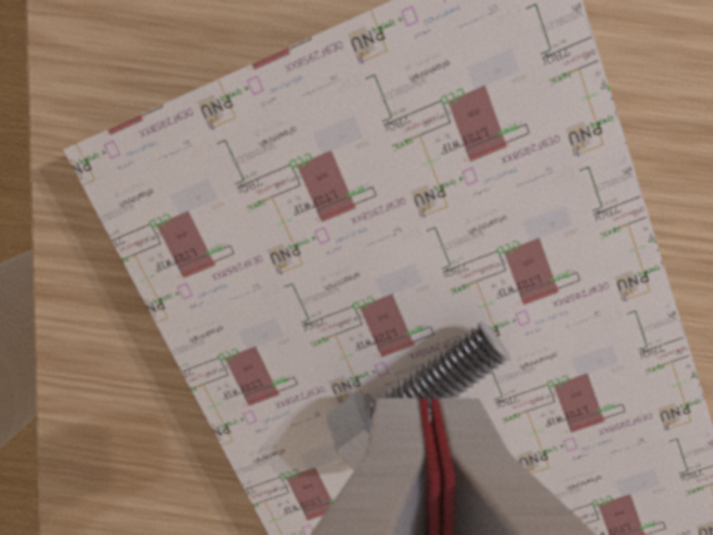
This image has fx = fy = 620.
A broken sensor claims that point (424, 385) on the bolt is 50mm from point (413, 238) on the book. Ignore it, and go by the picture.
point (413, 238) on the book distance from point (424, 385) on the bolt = 48mm
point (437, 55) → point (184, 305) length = 118mm
